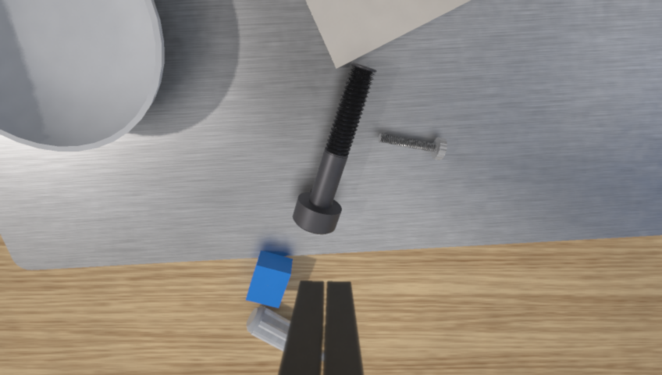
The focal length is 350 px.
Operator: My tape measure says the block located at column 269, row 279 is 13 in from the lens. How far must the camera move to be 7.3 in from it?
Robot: 5.7 in
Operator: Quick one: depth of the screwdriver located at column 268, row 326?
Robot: 13.9 in
